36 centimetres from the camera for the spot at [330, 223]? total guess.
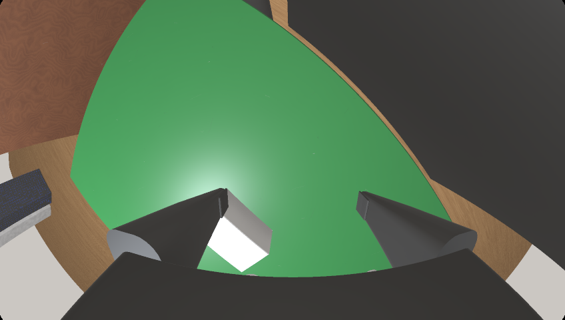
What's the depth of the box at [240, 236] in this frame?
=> 22.1 centimetres
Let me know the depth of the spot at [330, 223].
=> 27.4 centimetres
